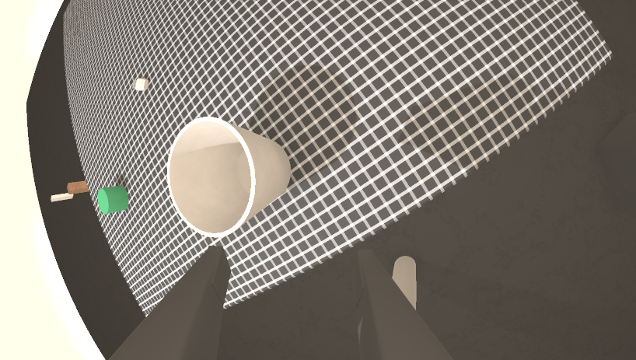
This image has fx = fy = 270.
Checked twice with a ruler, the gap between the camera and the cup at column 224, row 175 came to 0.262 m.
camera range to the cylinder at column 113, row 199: 0.335 m
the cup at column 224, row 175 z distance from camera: 0.262 m
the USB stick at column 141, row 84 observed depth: 0.319 m
